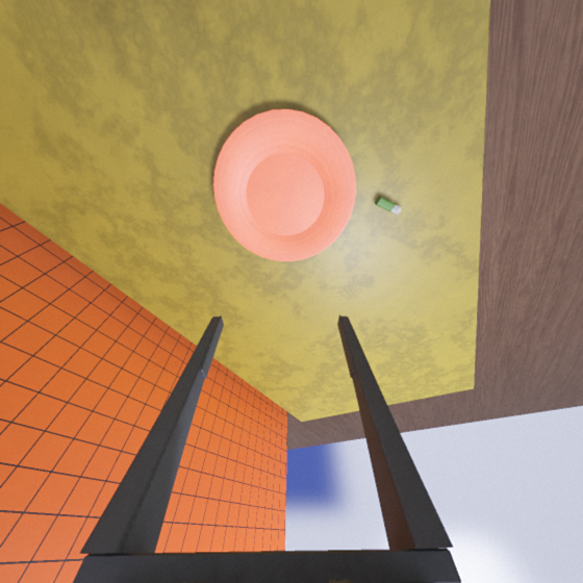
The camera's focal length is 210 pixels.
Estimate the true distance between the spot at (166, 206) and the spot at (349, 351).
38.7 centimeters

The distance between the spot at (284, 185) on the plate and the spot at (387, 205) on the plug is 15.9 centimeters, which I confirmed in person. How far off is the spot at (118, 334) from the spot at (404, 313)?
66.2 centimeters

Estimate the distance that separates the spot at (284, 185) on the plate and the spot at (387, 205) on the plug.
15.9 centimeters

